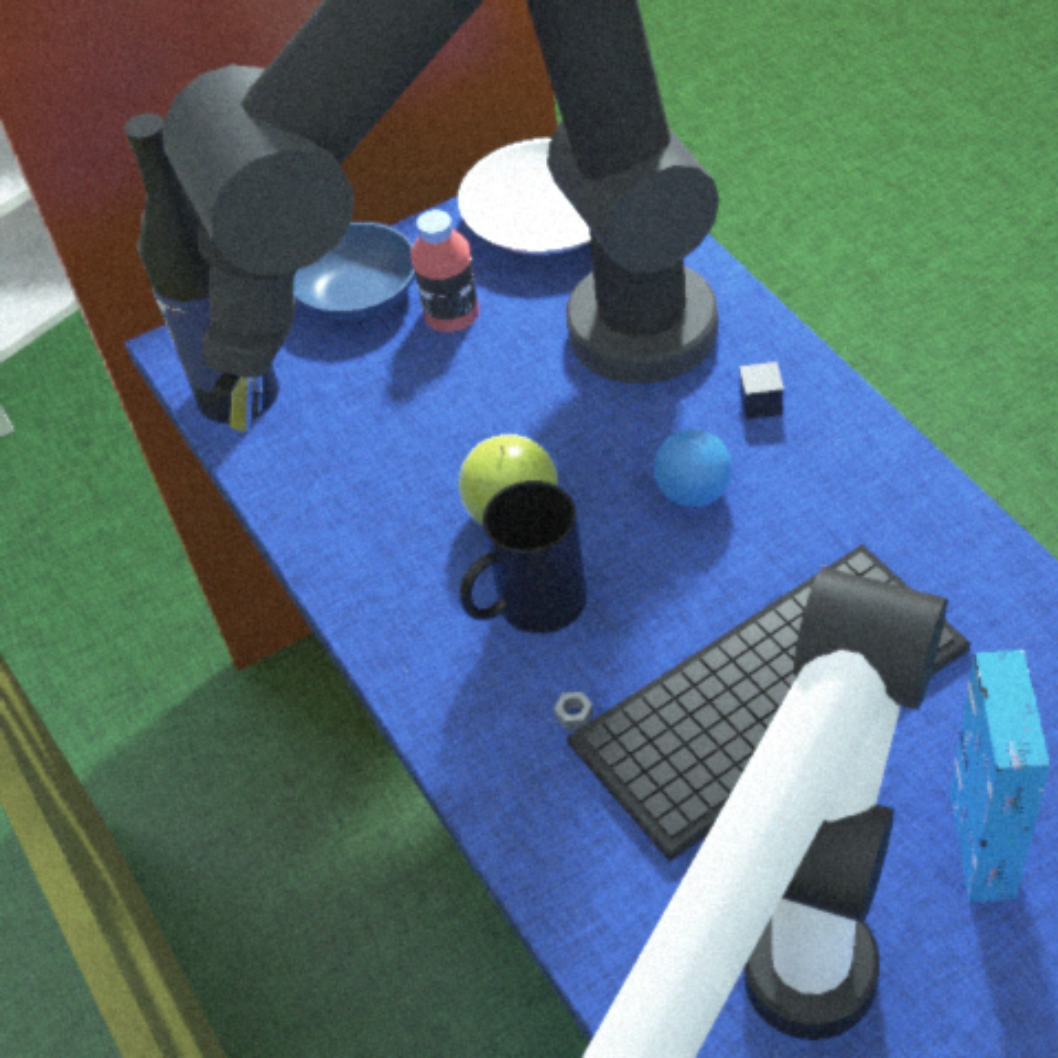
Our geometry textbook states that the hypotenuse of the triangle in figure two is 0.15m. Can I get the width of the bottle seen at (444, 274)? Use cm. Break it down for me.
Distance ≈ 152.5 cm
Edges: (415, 276), (471, 265)
Span in the image = √((471 − 415)² + (276 − 265)²) = 57 px
Focal length ≈ 1660 px
Real span = distance × span in the image ÷ focal length = 152.5 × 57 ÷ 1660 = 5.2 cm
